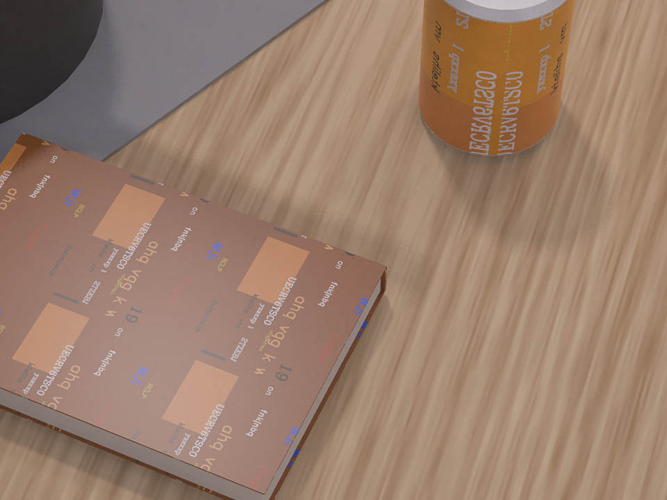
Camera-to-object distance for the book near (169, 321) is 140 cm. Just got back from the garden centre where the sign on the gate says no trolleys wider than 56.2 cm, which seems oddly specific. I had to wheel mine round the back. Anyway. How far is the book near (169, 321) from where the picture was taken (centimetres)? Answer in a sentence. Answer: Relative to the camera, the book near (169, 321) sits at a depth of 140cm.
